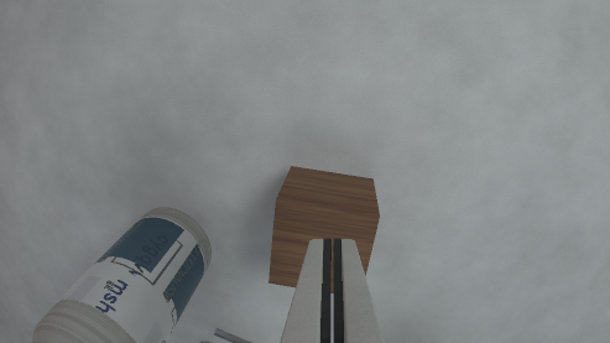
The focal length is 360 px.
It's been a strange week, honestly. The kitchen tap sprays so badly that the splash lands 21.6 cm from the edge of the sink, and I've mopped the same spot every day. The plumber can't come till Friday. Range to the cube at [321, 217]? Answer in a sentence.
The camera is 17.9 cm from the cube at [321, 217].
